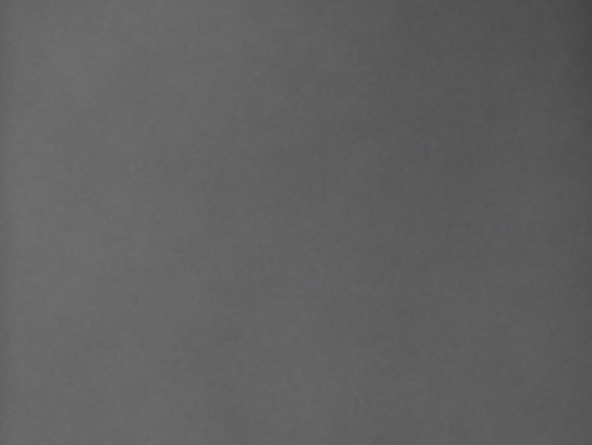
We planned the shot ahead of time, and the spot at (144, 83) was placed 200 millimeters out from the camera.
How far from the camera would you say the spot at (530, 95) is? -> Approx. 186 millimeters.
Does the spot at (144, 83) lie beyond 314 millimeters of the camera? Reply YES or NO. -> NO.
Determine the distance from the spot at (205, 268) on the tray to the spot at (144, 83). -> Approx. 38 millimeters.
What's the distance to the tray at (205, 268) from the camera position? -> Approx. 187 millimeters.
